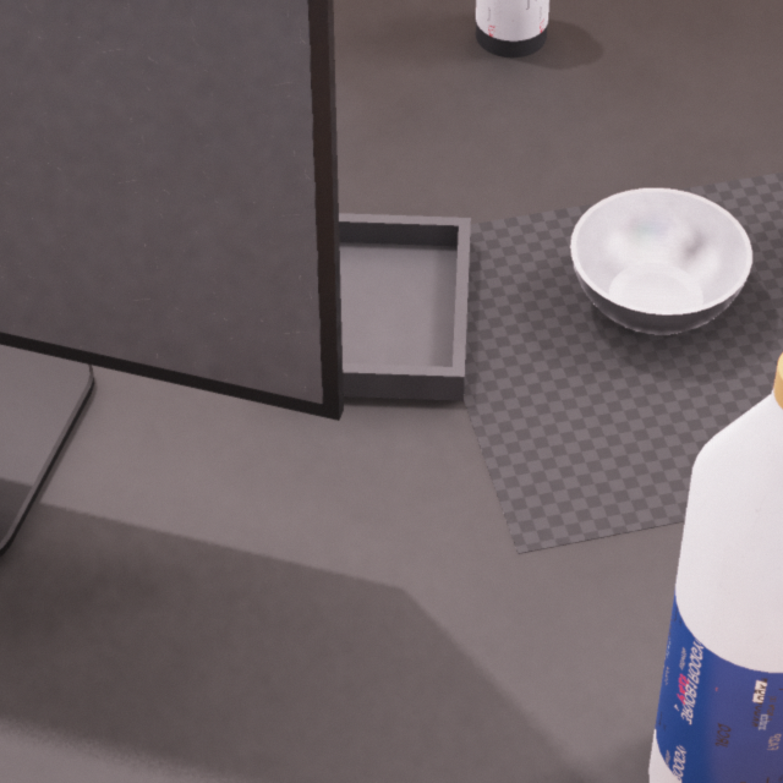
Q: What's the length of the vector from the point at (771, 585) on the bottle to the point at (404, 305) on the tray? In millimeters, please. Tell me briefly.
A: Straight line: 466 mm.
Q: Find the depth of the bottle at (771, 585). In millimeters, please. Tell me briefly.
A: Its depth is about 1004 mm.
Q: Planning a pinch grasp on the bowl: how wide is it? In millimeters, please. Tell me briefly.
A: Probably around 108 mm.
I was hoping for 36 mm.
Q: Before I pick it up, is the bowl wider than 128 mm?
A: No.
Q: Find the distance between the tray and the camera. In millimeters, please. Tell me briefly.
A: The camera is 1416 mm from the tray.
